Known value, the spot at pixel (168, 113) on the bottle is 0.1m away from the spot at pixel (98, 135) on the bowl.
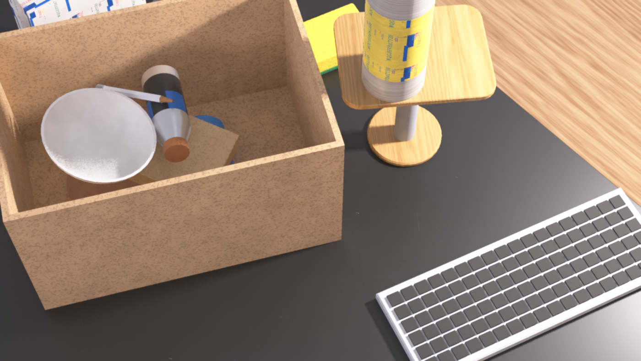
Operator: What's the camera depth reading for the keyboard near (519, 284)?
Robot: Around 1.59m
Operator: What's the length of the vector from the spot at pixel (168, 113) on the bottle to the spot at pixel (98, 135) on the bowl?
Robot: 0.1m
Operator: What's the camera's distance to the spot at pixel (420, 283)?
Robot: Around 1.59m
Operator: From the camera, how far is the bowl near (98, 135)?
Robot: Around 1.54m
